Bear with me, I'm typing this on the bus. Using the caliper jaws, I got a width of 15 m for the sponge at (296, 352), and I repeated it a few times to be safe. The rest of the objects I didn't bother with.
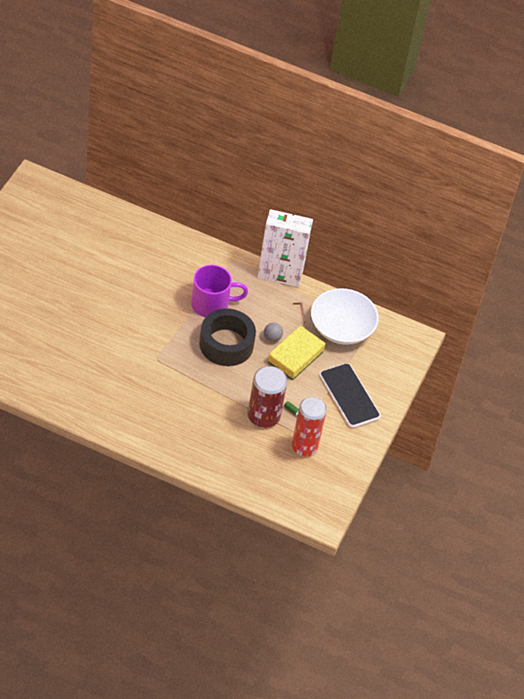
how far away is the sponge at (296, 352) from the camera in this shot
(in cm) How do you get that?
15 m can't be right, so I'll go by the picture.
Real size: about 7.2 cm
Opposite edges: (284, 340), (308, 365)
Size in the image = sqrt((308 - 284)^2 + (365 - 340)^2) = 35 px
Focal length: about 1830 px
Distance = focal length * real size / size in the image = 1830 * 7.2 / 35 = 376.5 cm
